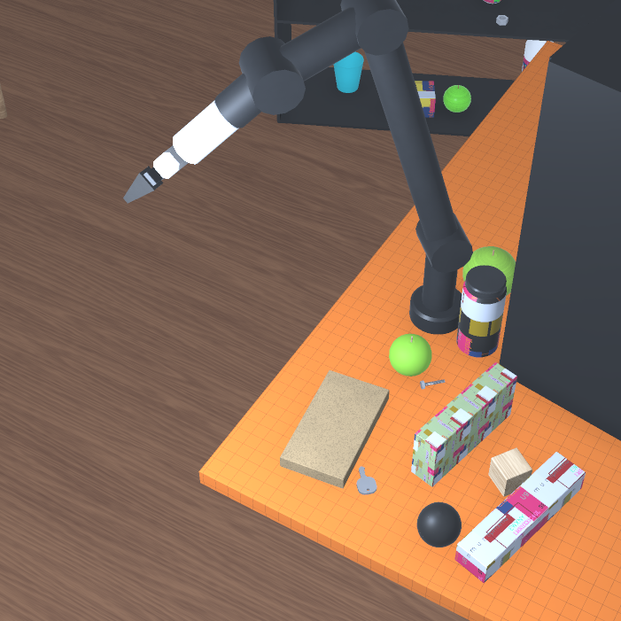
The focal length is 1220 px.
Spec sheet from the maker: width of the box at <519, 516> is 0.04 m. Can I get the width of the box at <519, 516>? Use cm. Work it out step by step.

Real span ≈ 4.0 cm, as given
No estimate is needed, so the answer is 4.0 cm.
